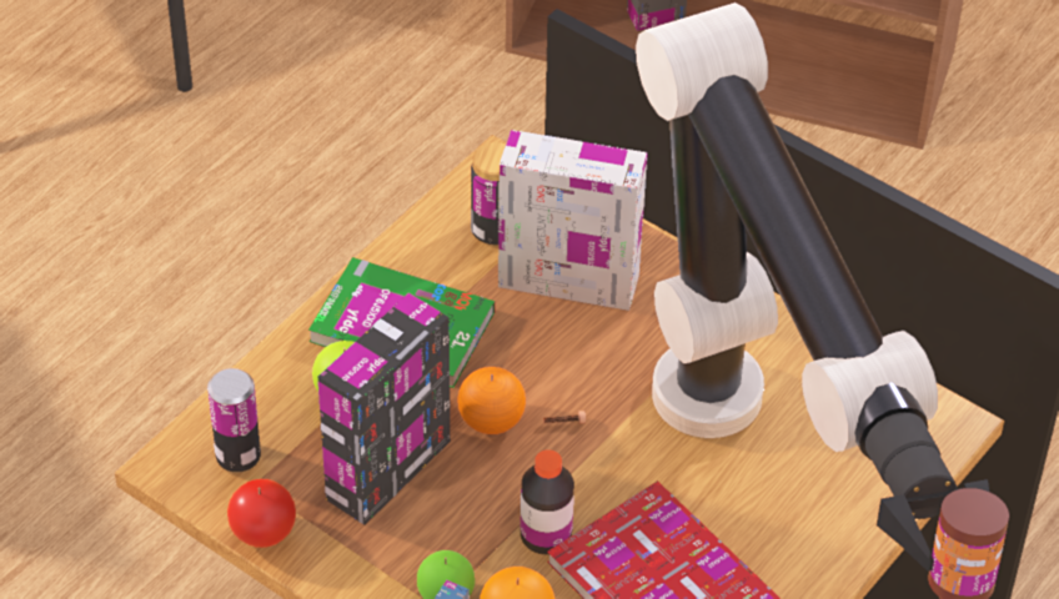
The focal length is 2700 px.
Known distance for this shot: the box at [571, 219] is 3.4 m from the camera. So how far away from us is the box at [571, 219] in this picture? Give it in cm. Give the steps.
Distance ≈ 340.0 cm (given)
So the depth is 340.0 cm.
